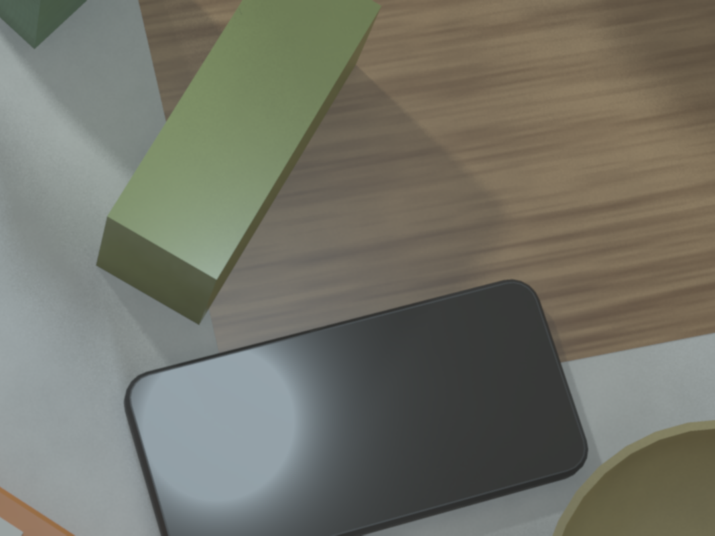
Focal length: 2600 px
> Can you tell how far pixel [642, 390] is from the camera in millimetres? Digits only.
919
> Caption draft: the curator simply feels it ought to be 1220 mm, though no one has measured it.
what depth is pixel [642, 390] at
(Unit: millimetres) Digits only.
919
